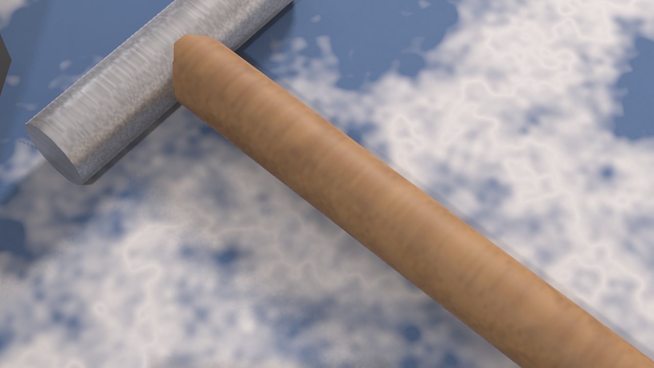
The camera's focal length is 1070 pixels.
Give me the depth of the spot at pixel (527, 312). 0.309 meters
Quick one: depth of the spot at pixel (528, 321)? 0.308 meters
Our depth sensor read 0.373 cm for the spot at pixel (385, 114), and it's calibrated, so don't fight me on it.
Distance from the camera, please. It looks closer to 0.373 meters, so I'd double-check that 0.373 cm.
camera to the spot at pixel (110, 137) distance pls 0.346 meters
